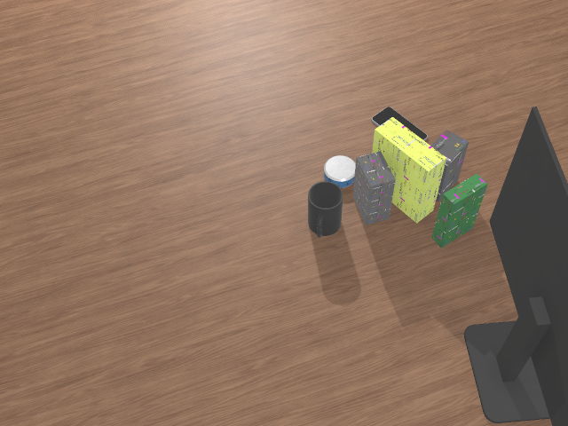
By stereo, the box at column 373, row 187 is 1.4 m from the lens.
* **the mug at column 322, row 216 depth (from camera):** 1.42 m
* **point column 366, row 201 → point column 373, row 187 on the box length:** 0.06 m
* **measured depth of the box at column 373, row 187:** 1.4 m
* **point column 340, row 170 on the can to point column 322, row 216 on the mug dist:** 0.18 m
